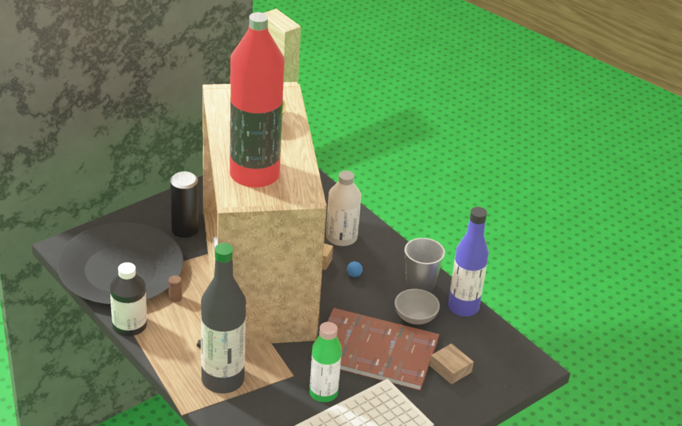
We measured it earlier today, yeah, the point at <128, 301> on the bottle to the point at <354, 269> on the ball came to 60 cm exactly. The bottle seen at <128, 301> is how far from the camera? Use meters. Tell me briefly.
The depth is 3.14 metres.

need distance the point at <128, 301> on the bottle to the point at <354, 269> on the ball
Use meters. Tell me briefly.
The answer is 0.6 metres.

